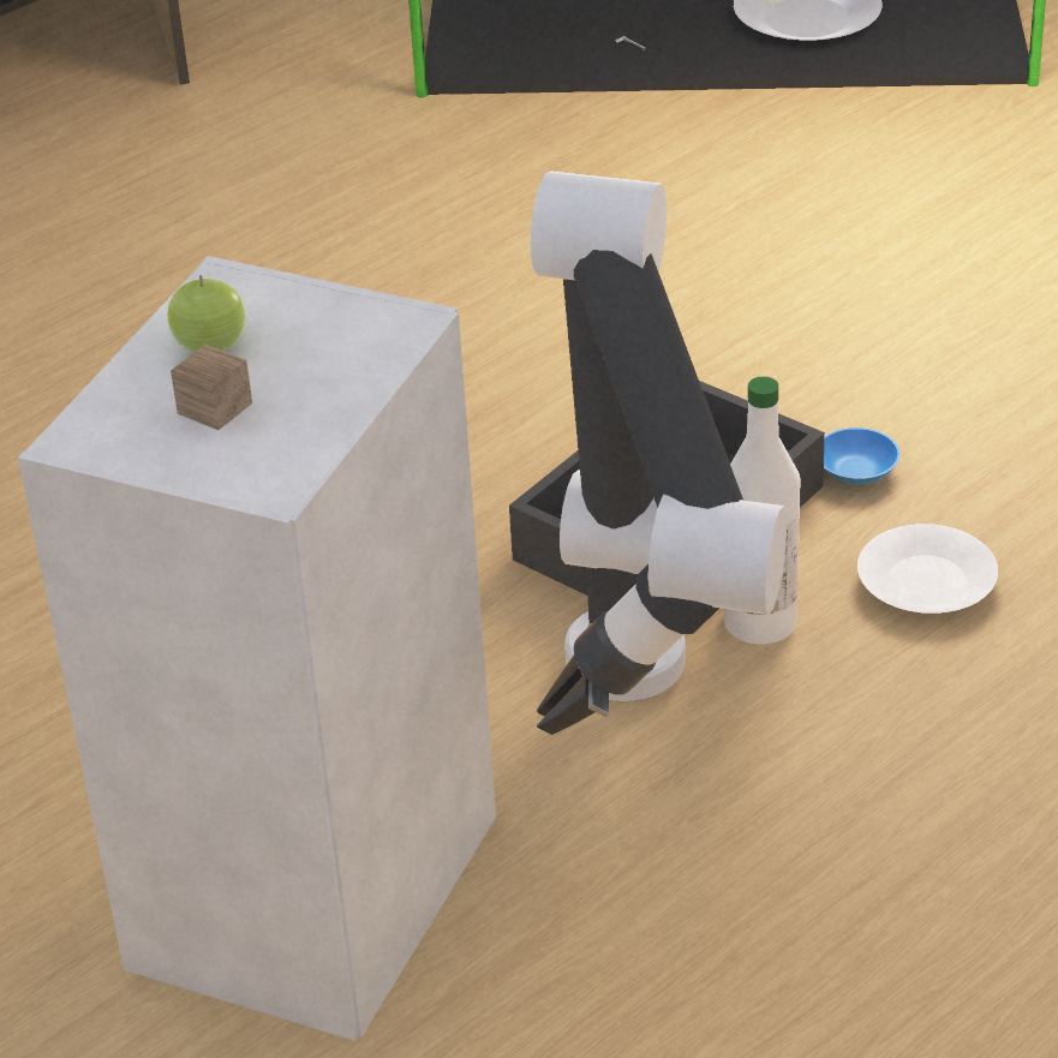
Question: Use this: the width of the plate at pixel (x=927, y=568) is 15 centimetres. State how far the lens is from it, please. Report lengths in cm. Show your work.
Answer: Actual span = 15.0 cm (given)
Edge pixels: (858, 568), (997, 568)
Span in the image = 997 - 858 = 139 px
Focal length: about 2680 px
Distance = focal length * actual span / span in the image = 2680 * 15.0 / 139 = 289.2 cm
